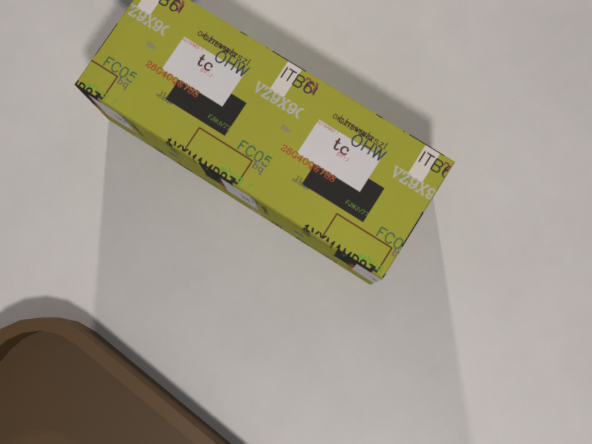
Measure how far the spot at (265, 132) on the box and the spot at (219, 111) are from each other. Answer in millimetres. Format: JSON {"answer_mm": 28}
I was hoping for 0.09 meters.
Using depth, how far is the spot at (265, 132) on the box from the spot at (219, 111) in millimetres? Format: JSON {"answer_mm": 28}
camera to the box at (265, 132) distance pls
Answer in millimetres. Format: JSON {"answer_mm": 384}
